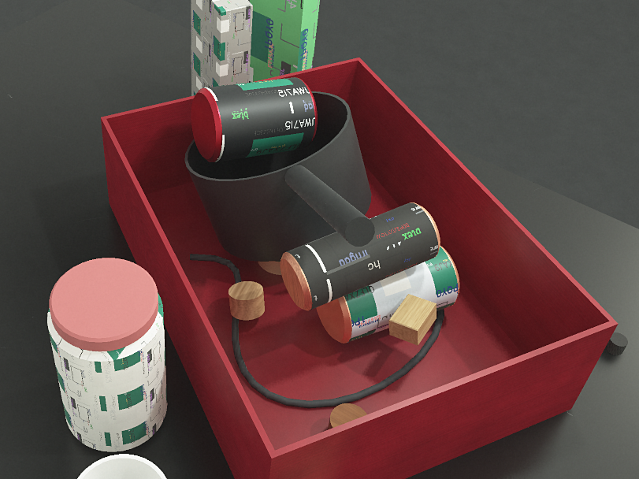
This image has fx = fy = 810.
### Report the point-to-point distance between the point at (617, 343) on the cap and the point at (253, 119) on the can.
0.396 metres

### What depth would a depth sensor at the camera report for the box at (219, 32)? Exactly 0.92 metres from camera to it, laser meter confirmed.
0.92 metres

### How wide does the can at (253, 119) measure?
0.073 metres

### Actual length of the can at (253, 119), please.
0.13 metres

